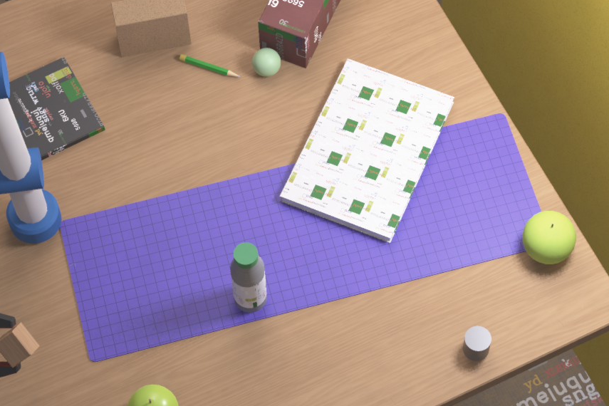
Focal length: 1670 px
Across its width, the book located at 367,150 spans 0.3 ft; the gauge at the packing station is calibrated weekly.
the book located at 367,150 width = 0.3 ft.
